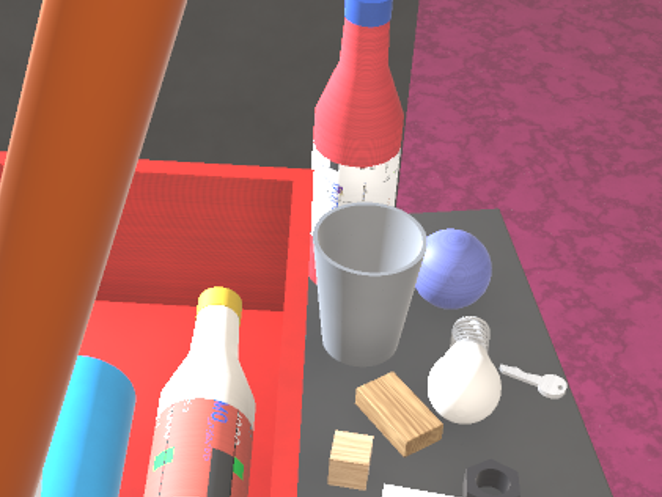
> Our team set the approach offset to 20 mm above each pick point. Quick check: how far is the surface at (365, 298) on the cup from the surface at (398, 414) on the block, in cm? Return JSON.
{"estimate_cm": 7.8}
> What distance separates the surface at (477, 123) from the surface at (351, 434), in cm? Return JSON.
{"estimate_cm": 168.8}
